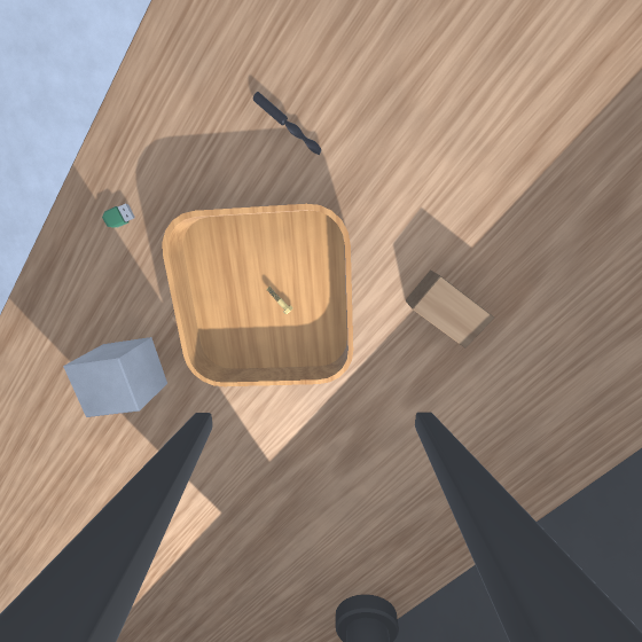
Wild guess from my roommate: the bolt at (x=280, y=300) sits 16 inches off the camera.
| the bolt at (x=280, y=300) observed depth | 13 inches |
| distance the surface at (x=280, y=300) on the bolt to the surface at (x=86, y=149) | 9 inches |
